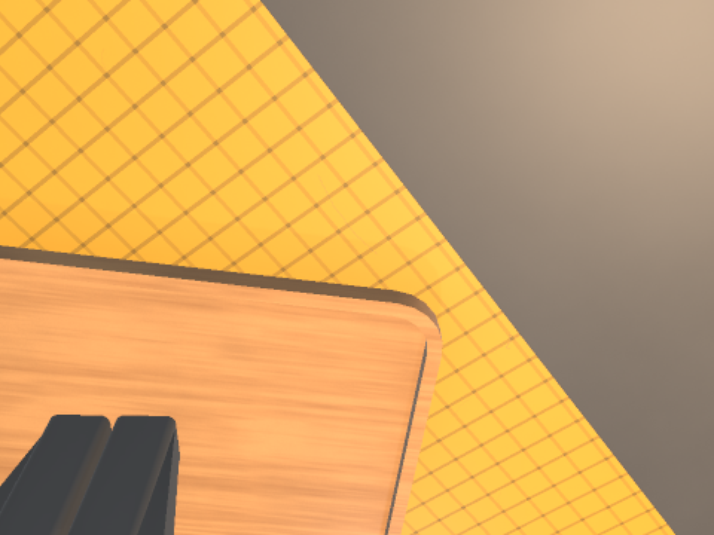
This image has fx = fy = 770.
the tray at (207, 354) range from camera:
37.1 centimeters
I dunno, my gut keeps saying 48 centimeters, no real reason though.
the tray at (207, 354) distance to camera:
37.1 centimeters
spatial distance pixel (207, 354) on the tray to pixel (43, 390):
8.5 centimeters
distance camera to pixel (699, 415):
39.6 centimeters
